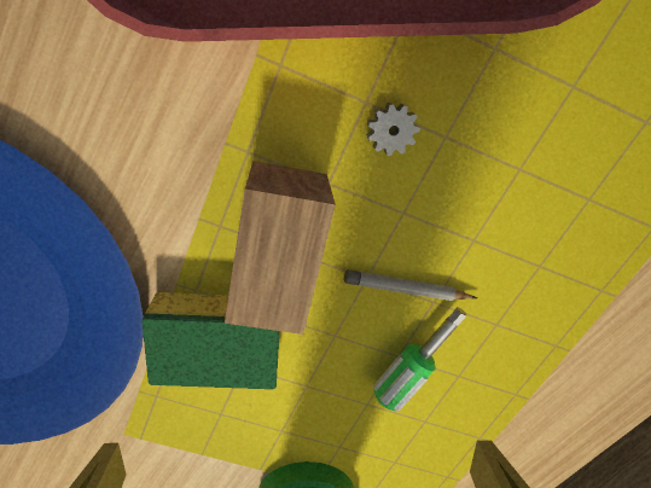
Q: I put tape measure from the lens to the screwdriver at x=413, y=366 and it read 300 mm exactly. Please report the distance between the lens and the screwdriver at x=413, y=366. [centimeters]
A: 30
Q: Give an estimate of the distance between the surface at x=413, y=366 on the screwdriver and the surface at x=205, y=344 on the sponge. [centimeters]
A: 14.5
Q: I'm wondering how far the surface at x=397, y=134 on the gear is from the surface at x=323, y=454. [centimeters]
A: 28.3
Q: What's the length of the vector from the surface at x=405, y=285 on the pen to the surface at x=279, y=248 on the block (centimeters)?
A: 10.7
